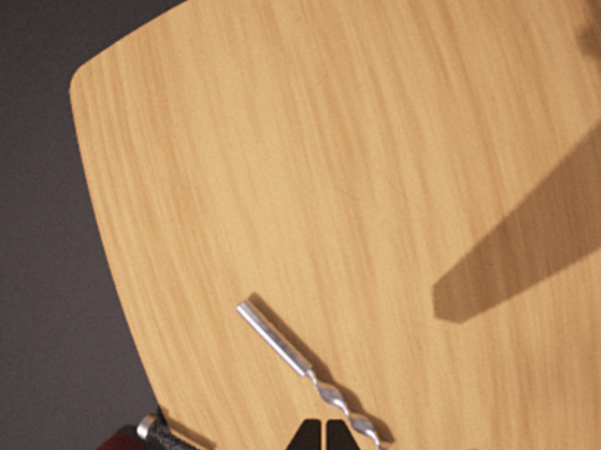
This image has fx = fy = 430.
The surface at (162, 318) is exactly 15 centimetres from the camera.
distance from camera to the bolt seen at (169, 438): 14.9 centimetres
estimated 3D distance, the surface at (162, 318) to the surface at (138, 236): 3.1 centimetres
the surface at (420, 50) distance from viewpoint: 11.1 centimetres
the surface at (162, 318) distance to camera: 15 centimetres
